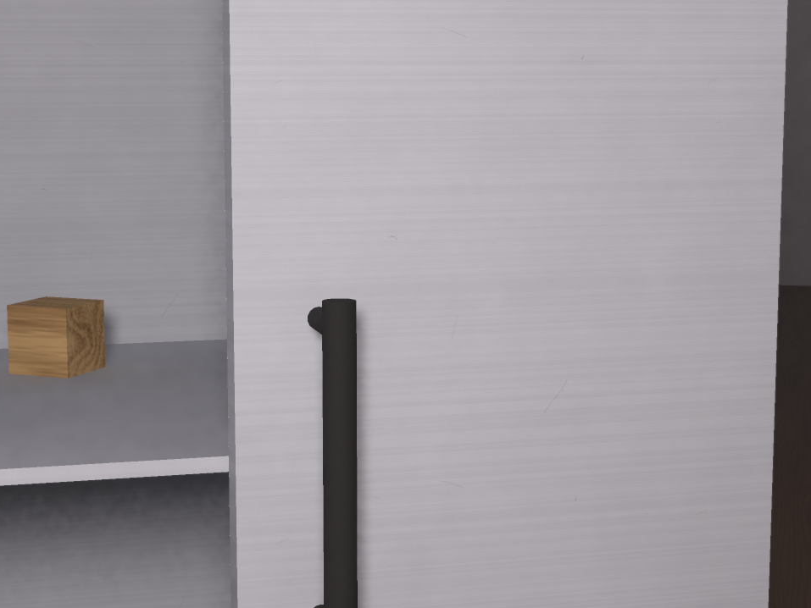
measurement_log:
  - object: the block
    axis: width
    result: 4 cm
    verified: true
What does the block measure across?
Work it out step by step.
Physical size ~ 4.0 cm (from the question)
There's nothing to calculate: the width is 4.0 cm.
